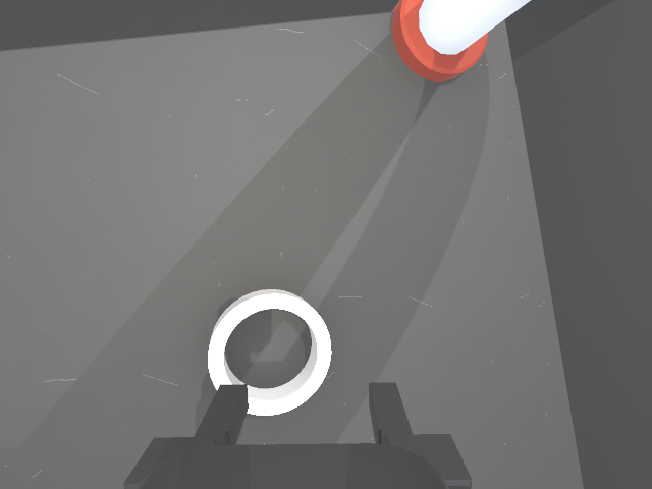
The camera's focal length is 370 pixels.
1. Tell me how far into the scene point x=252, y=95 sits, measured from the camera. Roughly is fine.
approx. 0.31 metres
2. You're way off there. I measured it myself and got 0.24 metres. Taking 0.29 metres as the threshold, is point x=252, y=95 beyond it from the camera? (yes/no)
no
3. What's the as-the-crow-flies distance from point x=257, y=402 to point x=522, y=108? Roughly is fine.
approx. 0.48 metres
